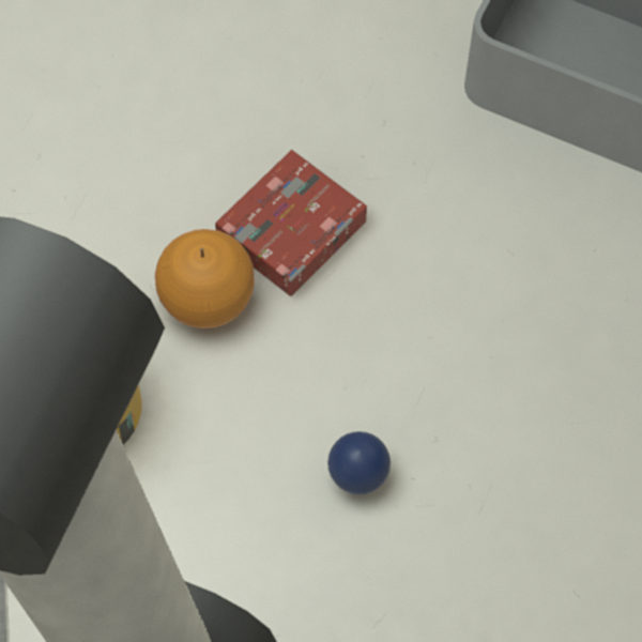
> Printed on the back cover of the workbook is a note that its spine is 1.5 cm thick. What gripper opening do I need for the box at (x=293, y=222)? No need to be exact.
roughly 9 cm
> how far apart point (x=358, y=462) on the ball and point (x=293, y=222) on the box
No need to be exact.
It comes to 20 cm.
